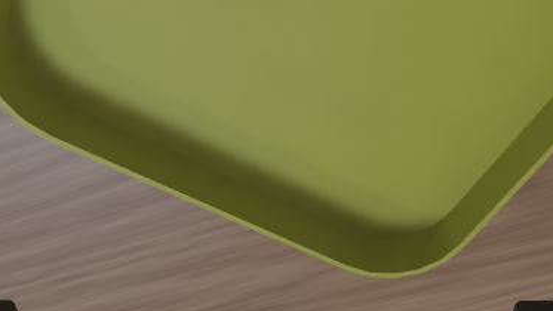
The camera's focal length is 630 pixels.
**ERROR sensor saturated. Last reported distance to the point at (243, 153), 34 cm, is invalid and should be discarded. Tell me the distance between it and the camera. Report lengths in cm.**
26cm

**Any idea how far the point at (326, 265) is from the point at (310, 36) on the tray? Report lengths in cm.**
11.7cm

